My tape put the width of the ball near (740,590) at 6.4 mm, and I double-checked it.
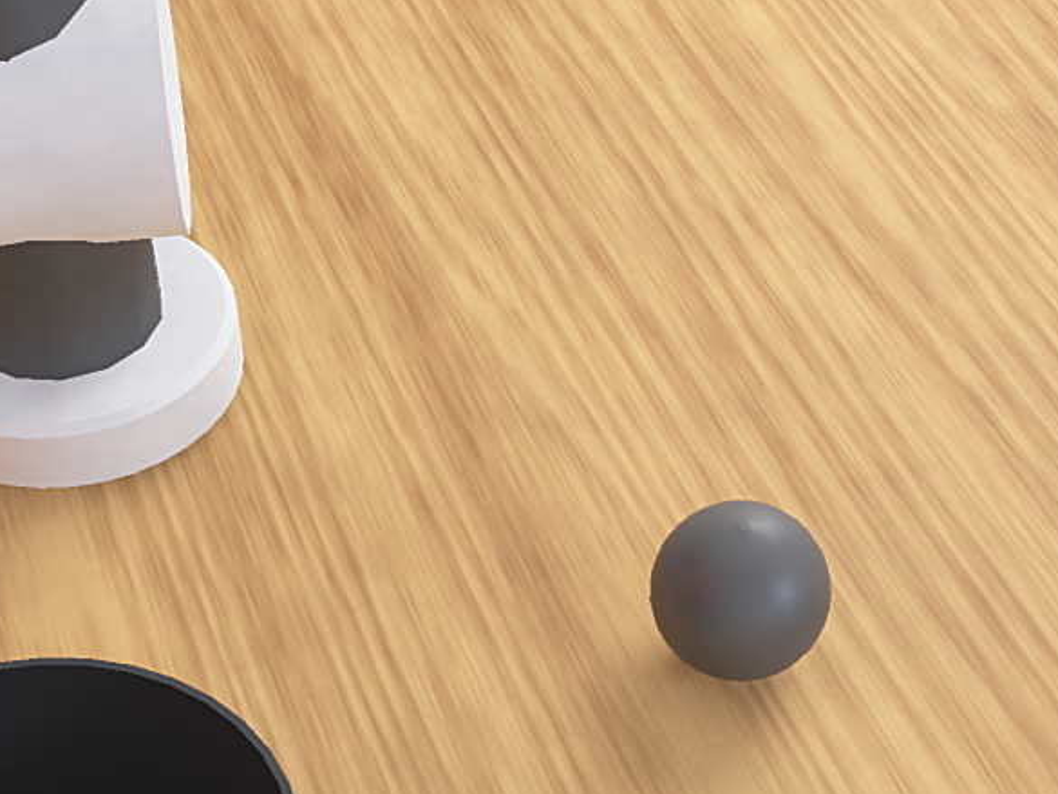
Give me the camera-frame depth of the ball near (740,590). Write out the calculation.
6.4 mm can't be right, so I'll go by the picture.
True size ~ 6.4 cm
Opposite edges: (659, 550), (819, 630)
Size in the image = sqrt((819 - 659)**2 + (630 - 550)**2) = 179 px
Focal length ~ 2240 px
Distance = focal length * true size / size in the image = 2240 * 6.4 / 179 = 80.1 cm
